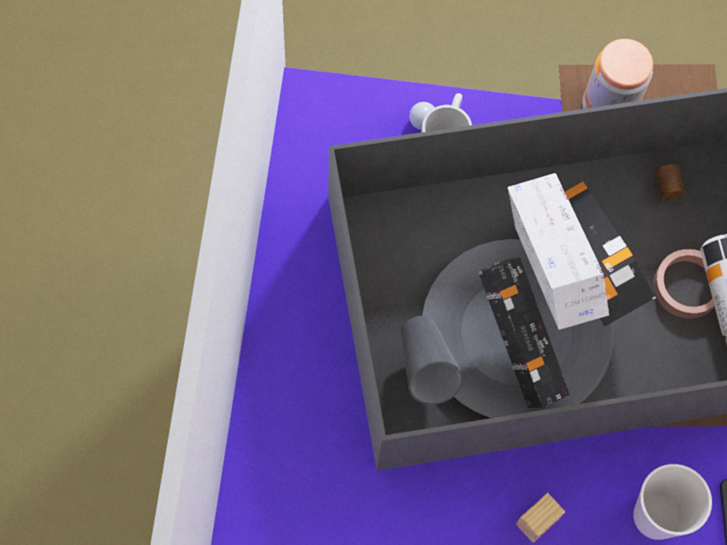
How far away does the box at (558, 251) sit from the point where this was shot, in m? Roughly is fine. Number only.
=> 1.8
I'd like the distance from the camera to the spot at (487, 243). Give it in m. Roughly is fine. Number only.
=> 2.1
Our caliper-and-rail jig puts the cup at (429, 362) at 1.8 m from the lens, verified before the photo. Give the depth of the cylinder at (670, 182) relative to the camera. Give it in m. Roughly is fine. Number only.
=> 2
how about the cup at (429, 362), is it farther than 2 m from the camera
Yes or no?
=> No
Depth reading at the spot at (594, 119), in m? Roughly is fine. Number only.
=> 1.9
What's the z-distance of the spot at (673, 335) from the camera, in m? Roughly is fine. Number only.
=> 2
